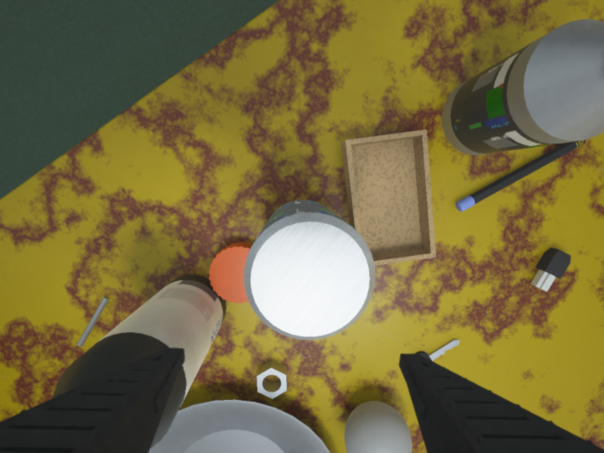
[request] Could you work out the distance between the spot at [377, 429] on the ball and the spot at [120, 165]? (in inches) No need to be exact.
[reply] 12
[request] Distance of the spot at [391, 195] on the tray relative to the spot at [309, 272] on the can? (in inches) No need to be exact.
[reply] 6
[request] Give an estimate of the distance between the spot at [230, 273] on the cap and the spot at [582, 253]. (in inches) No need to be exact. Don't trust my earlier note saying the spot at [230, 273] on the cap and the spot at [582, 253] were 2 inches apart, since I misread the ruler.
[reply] 12
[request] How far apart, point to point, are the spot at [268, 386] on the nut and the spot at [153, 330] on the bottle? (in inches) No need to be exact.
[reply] 6
